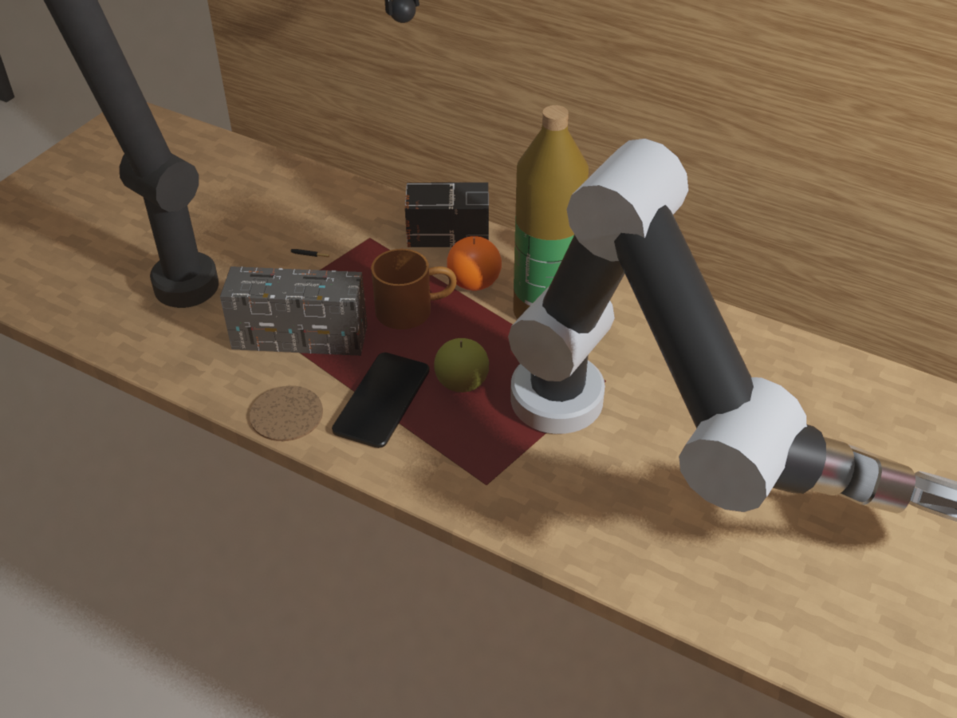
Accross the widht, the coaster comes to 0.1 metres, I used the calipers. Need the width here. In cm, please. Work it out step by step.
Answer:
Actual span ≈ 10.0 cm (from the question)
There's nothing to calculate: the width is 10.0 cm.
